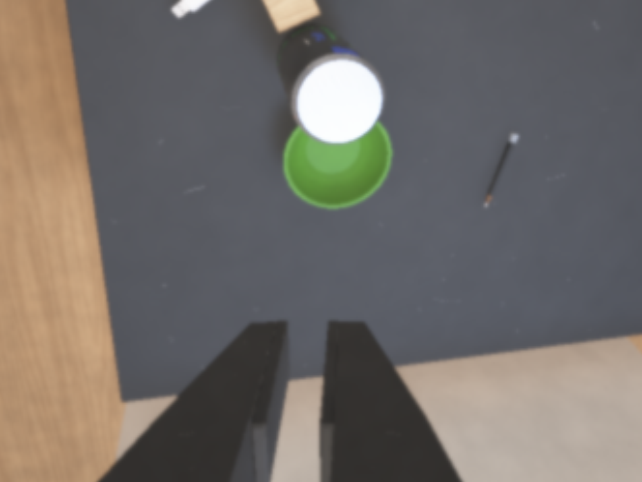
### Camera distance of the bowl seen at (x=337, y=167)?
50.8 centimeters.

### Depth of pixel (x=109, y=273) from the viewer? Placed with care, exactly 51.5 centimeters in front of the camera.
51.5 centimeters.

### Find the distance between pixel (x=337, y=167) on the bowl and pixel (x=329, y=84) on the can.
16.5 centimeters.

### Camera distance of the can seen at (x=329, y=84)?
32.8 centimeters.

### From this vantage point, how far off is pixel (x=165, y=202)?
48.4 centimeters.

